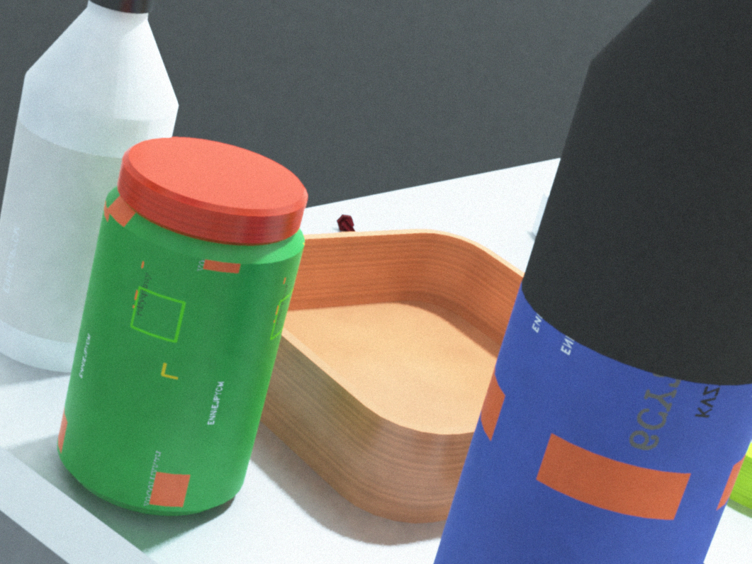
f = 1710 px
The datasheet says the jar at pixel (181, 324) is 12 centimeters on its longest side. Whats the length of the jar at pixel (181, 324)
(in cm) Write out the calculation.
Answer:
True size = 12.0 cm, as given
No estimate is needed, so the answer is 12.0 cm.
